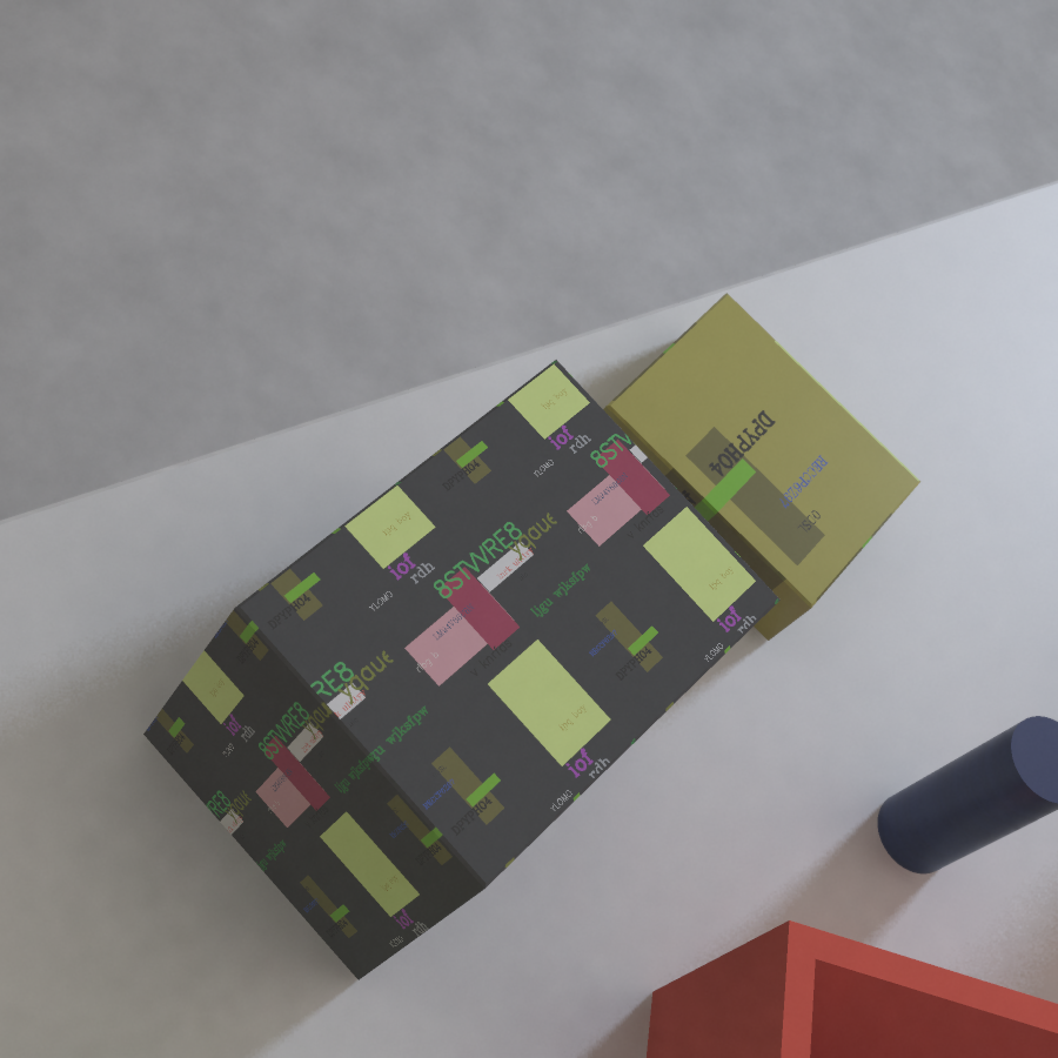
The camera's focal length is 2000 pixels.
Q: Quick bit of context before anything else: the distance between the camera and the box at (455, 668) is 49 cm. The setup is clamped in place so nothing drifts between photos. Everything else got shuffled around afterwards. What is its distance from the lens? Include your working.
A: Distance ≈ 49.0 cm (your figure)
Answer: 49.0 cm
